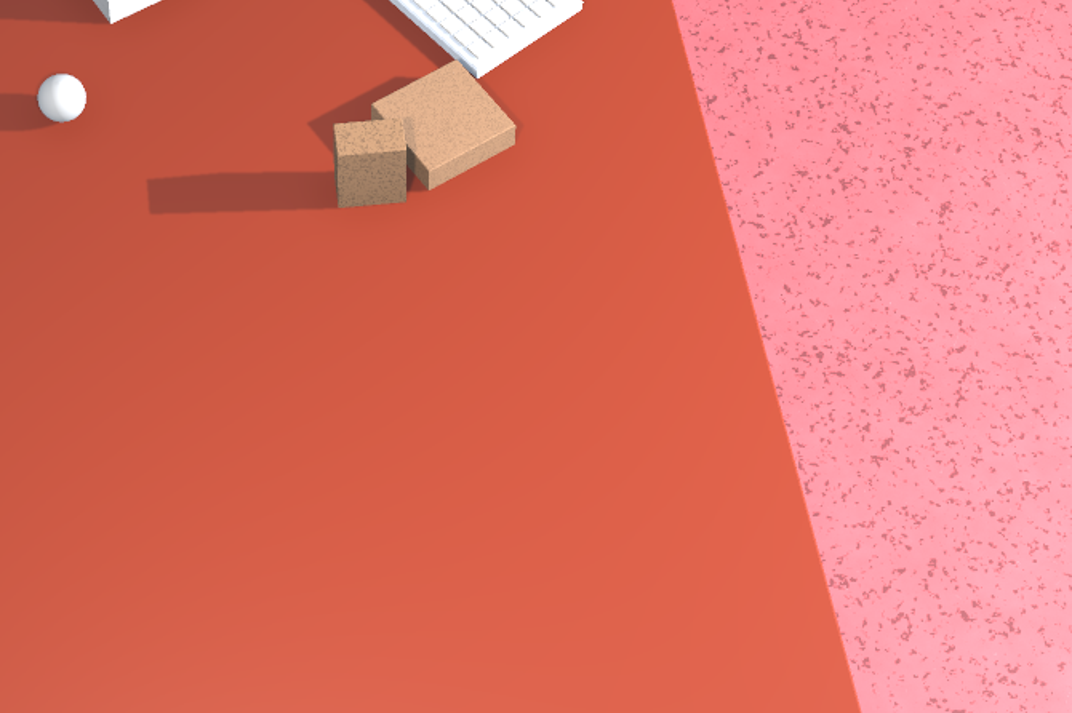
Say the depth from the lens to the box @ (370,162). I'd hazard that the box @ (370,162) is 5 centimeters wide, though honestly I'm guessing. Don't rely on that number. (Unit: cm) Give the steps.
Physical size ≈ 6.2 cm
Opposite edges: (335, 165), (405, 159)
Size in pixels = √((405 - 335)² + (165 - 159)²) = 70 px
Focal length ≈ 3260 px
Distance = focal length × physical size / size in pixels = 3260 × 6.2 / 70 = 288.7 cm
